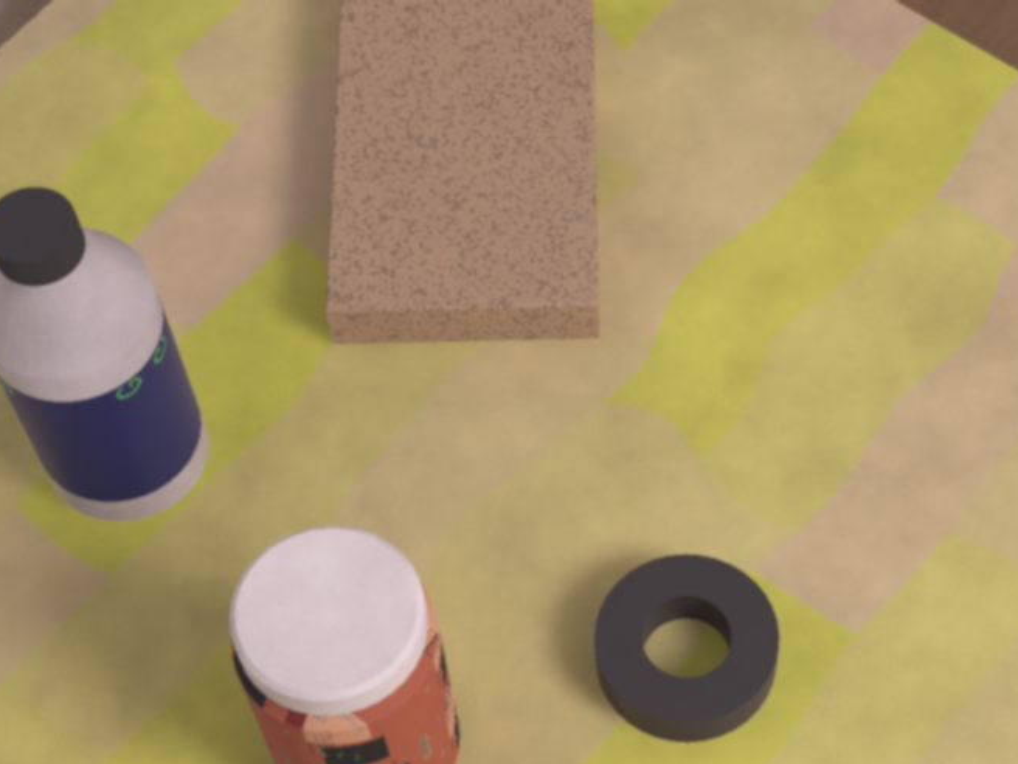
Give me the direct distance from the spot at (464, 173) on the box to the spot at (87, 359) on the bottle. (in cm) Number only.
19.6

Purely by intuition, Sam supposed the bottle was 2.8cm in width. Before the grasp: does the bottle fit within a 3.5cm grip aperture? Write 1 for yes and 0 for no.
0

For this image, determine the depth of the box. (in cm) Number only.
86

